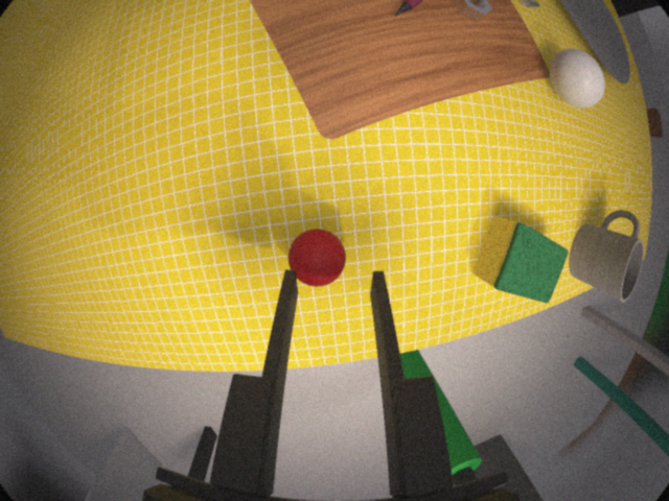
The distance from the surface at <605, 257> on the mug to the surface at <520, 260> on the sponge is 14.7 centimetres.
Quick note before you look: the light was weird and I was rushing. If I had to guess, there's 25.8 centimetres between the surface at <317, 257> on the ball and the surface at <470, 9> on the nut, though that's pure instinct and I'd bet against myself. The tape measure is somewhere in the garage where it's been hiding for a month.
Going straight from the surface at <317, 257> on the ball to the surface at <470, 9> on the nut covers 26.1 centimetres.
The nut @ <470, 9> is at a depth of 13 centimetres.
